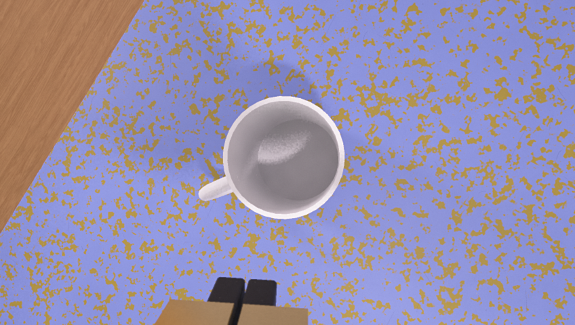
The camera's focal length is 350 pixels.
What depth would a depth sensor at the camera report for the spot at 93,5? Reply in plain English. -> In camera coordinates, the spot at 93,5 has a depth of 118.3 cm.
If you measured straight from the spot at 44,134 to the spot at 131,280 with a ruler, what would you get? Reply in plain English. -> The distance from the spot at 44,134 to the spot at 131,280 is 110.7 cm.
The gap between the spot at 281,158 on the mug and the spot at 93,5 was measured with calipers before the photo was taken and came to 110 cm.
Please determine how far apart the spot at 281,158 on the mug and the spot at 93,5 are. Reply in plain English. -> The Euclidean distance from the spot at 281,158 on the mug to the spot at 93,5 measures 110 cm.
